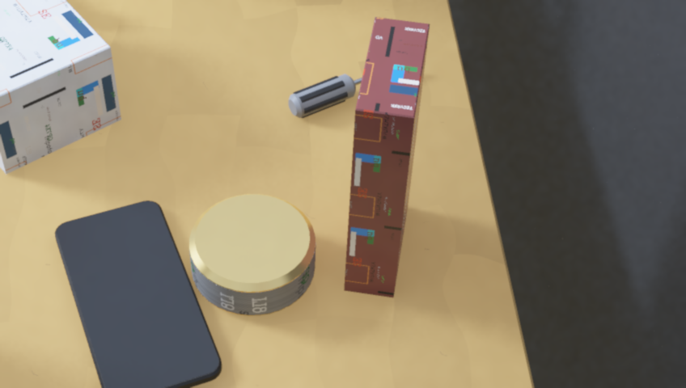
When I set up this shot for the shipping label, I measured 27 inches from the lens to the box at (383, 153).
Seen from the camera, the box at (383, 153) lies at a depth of 27 inches.
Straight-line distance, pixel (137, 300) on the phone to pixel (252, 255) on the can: 3.3 inches.
